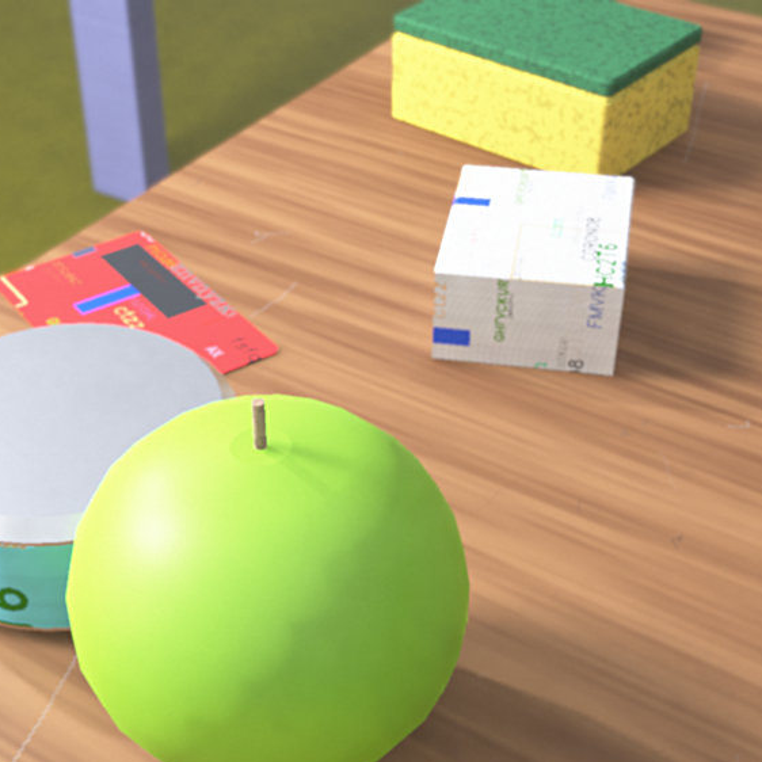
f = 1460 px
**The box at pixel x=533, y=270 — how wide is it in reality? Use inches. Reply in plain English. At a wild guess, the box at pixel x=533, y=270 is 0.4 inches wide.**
The span of the box at pixel x=533, y=270 from edge to edge is 2 inches.

